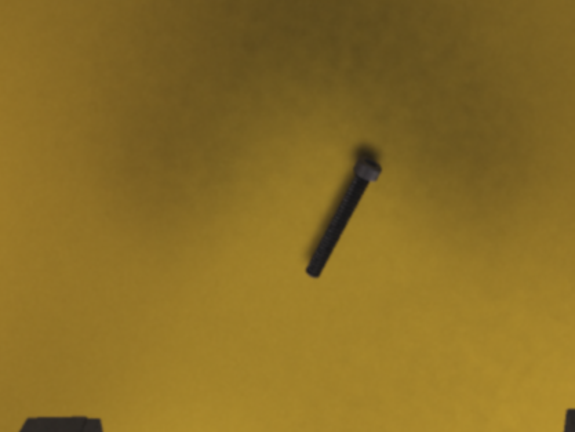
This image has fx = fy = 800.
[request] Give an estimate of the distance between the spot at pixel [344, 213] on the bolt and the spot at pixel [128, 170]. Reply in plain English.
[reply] The direct distance between the spot at pixel [344, 213] on the bolt and the spot at pixel [128, 170] works out to 3.8 centimetres.
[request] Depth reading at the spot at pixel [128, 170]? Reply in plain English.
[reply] Relative to the camera, the spot at pixel [128, 170] sits at a depth of 14 centimetres.
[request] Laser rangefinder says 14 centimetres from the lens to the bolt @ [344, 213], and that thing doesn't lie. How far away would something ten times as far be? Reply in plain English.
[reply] That would be 140 centimetres.
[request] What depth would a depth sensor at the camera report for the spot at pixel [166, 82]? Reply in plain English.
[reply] The distance between the lens and the spot at pixel [166, 82] is 13.3 centimetres.
